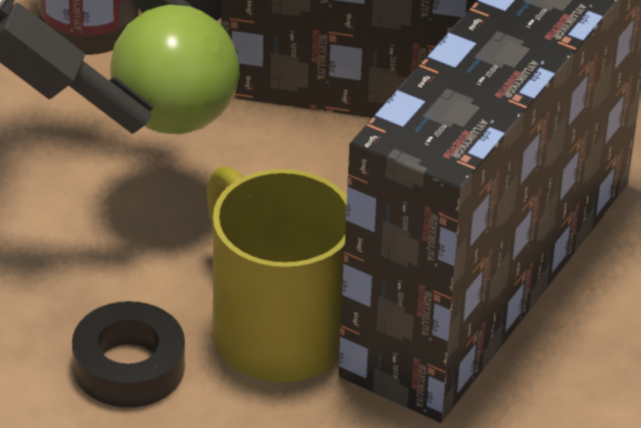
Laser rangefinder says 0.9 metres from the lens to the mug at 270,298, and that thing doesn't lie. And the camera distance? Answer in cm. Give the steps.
Distance ≈ 90.0 cm (your figure)
There's nothing to calculate: the depth is 90.0 cm.
